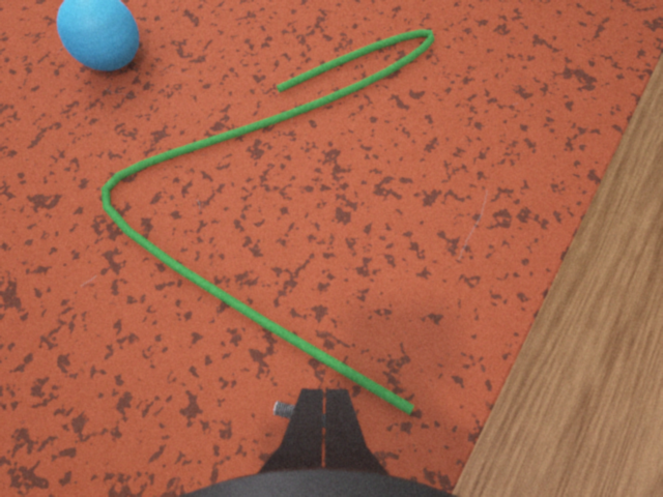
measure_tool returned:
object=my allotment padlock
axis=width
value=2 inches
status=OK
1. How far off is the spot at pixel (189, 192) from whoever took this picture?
Depth: 12.6 inches.
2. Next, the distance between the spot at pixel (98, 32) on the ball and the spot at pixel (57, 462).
About 11.3 inches apart.
